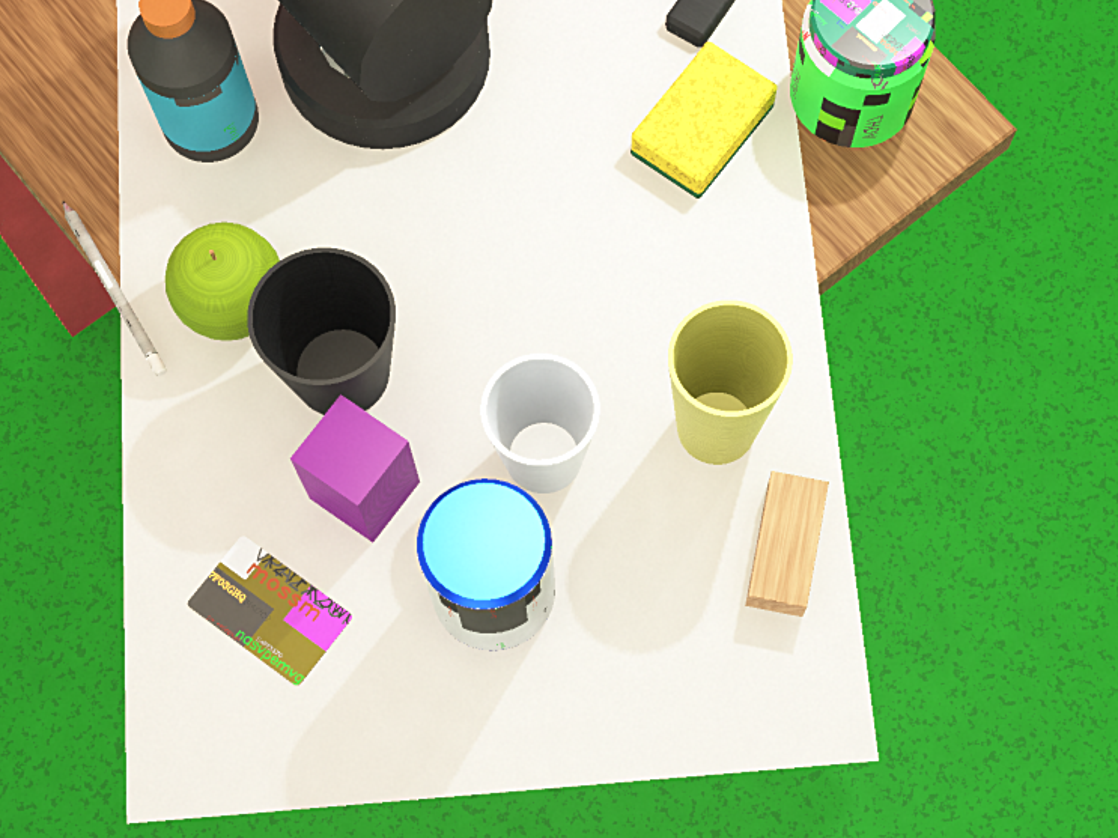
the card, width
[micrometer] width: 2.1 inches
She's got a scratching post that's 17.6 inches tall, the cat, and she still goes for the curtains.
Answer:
2.1 inches
